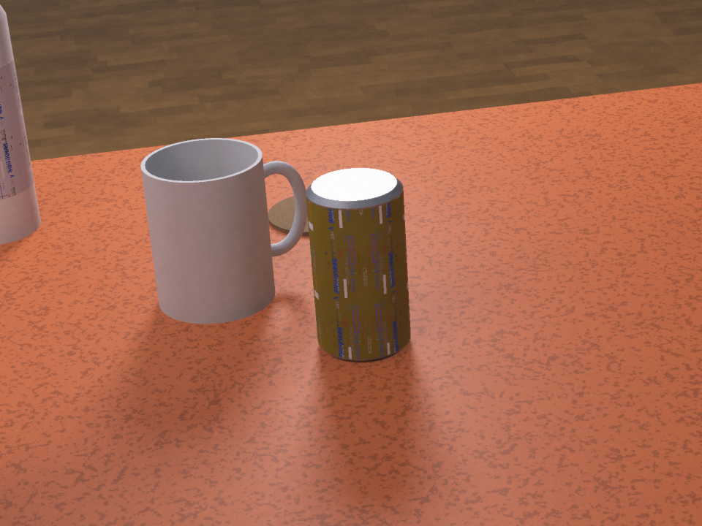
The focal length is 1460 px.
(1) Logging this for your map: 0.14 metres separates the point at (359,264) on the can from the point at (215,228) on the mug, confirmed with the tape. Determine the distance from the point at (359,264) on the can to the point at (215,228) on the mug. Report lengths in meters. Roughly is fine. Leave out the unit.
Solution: 0.14
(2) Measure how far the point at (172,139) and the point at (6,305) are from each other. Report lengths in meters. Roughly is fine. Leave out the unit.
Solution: 2.43
